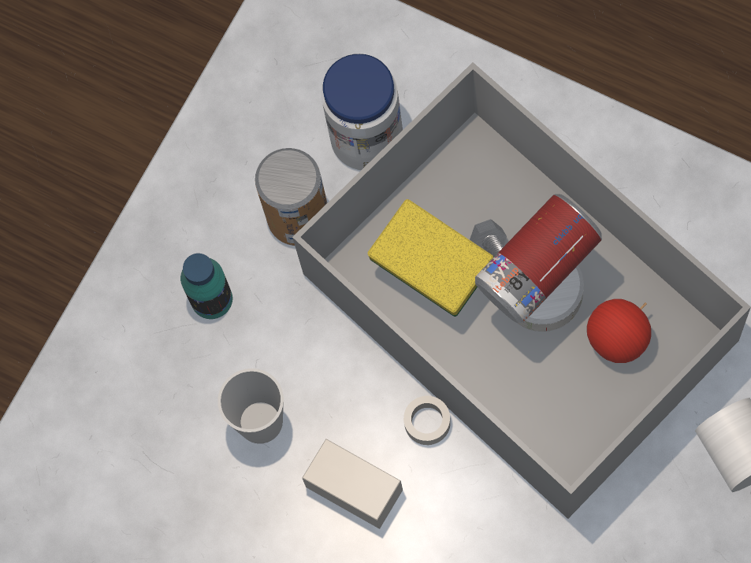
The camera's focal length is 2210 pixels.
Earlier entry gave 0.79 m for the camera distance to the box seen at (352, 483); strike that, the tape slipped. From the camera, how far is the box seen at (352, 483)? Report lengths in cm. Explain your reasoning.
Physical size ≈ 5.1 cm
Endpoints: (340, 505), (365, 461)
Size in the image = √((365 − 340)² + (505 − 461)²) = 51 px
Distance = focal length × physical size ÷ size in the image = 2210 × 5.1 ÷ 51 = 221.0 cm
